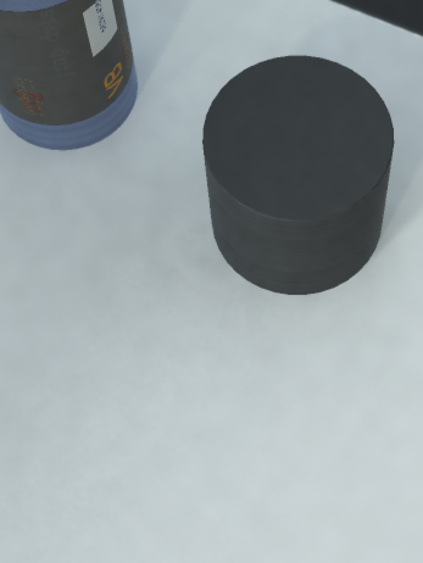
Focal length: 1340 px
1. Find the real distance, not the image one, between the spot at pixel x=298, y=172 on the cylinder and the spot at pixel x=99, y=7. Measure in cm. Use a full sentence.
The vector from the spot at pixel x=298, y=172 on the cylinder to the spot at pixel x=99, y=7 has a length of 6.9 cm.
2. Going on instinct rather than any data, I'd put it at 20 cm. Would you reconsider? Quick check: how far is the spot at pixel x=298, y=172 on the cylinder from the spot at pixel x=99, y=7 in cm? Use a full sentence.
From the spot at pixel x=298, y=172 on the cylinder to the spot at pixel x=99, y=7 it is 6.9 cm.
